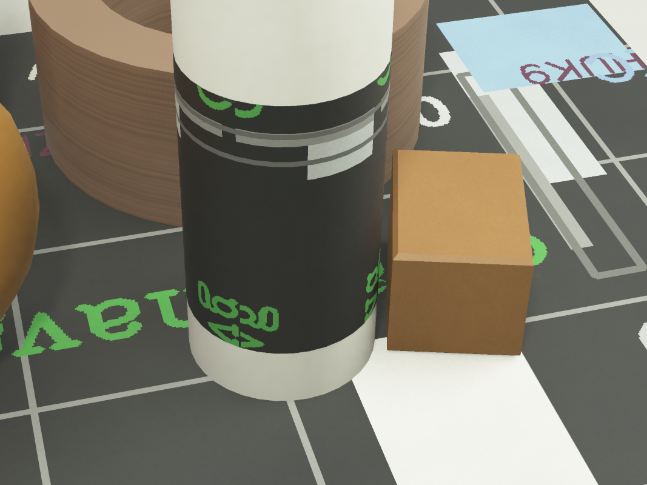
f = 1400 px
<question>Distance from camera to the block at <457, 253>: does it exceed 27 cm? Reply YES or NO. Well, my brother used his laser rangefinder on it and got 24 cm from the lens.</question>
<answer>NO.</answer>
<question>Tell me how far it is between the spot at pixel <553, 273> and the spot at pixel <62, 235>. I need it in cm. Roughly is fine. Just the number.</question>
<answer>10</answer>
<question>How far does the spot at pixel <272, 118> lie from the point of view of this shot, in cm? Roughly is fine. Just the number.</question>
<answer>21</answer>
